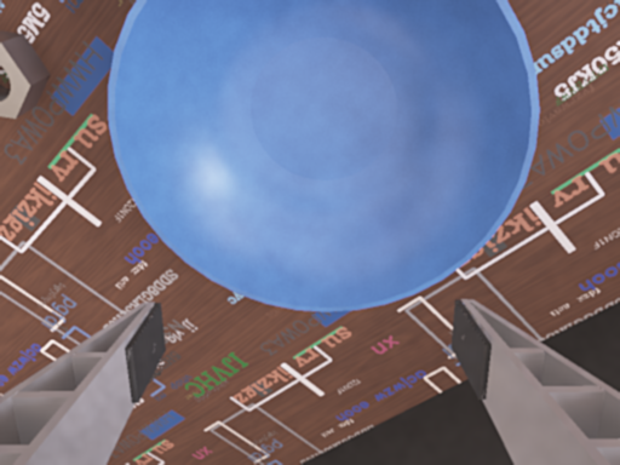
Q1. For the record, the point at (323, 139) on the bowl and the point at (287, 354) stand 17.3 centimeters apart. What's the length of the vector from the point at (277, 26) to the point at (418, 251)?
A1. 13.5 centimeters.

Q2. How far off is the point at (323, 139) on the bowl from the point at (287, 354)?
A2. 17.3 centimeters.

